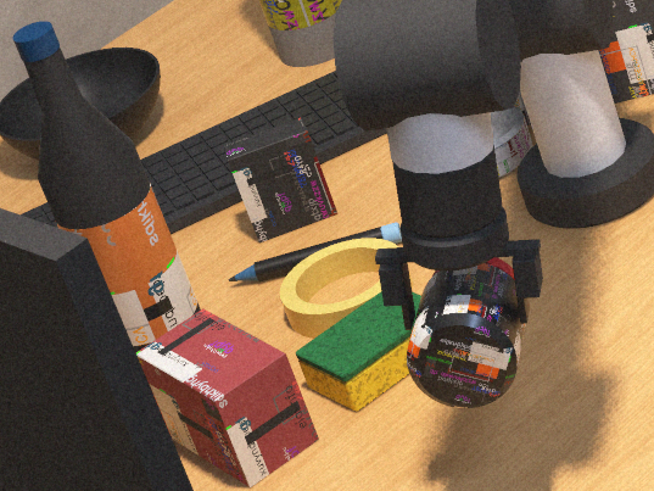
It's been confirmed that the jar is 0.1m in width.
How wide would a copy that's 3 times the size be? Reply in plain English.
Going by the figure you gave, it's 0.3m.
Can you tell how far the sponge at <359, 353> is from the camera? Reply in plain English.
The camera sees the sponge at <359, 353> at a depth of 2.78m.
